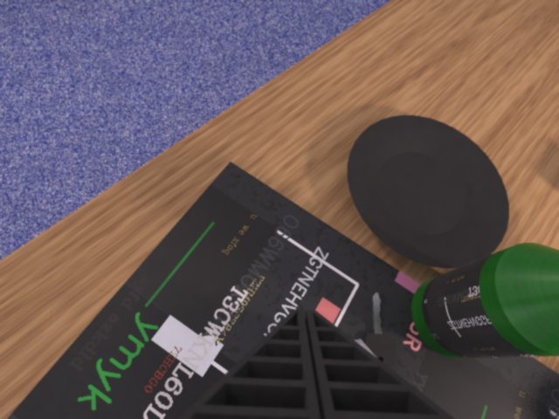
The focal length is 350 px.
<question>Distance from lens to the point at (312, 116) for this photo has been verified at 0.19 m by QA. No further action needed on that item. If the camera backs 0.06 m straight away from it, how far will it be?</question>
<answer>0.25 m</answer>
